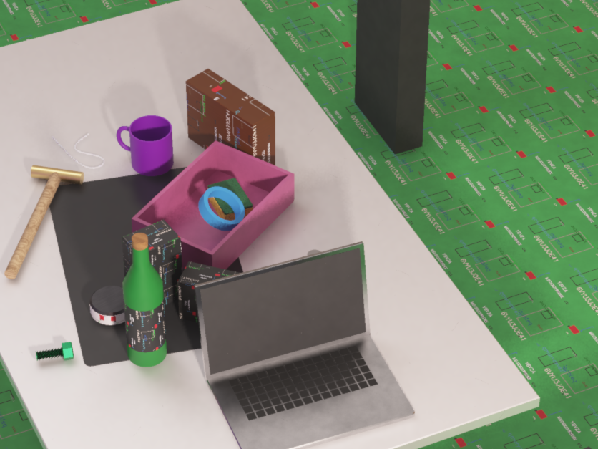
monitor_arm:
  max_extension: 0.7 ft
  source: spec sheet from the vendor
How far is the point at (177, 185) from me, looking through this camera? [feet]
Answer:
Approximately 14.1 ft.
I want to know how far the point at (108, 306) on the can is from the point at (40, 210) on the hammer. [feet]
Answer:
Approximately 1.1 ft.
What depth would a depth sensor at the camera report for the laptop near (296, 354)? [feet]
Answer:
I'd say 13.1 ft.
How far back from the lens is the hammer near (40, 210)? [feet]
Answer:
Around 14.1 ft.
